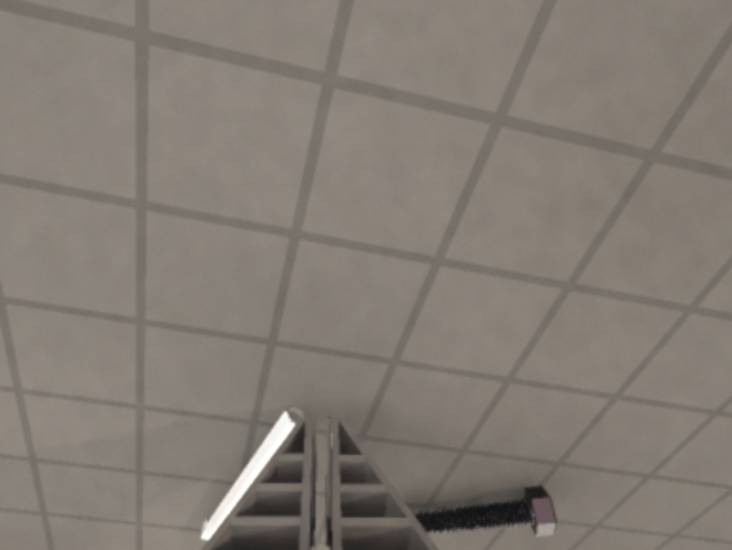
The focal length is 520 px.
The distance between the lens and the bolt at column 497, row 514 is 0.162 meters.
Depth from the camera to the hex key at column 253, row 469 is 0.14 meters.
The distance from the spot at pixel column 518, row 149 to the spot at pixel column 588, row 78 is 0.015 meters.
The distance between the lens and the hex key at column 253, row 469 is 0.14 meters.
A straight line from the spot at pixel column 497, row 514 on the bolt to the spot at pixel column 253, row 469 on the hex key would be 0.075 meters long.
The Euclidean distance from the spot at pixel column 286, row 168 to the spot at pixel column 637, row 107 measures 0.061 meters.
